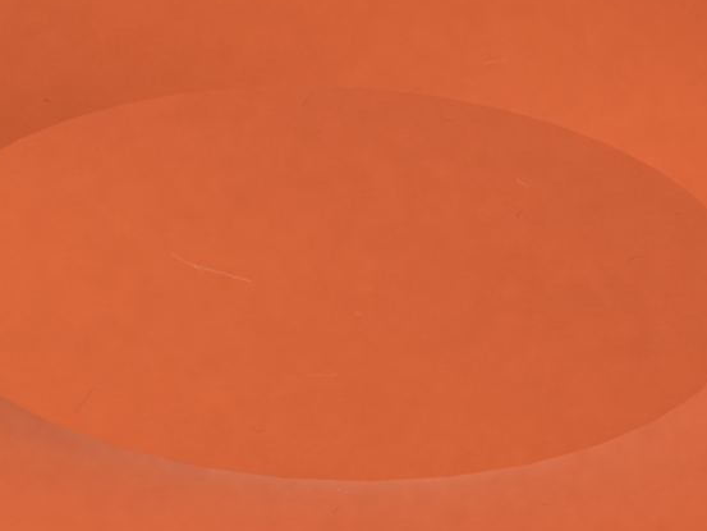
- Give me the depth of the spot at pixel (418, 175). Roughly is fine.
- about 0.32 m
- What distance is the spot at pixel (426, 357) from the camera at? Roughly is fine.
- about 0.28 m
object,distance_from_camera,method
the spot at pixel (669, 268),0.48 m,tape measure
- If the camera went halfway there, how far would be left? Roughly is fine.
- 0.24 m
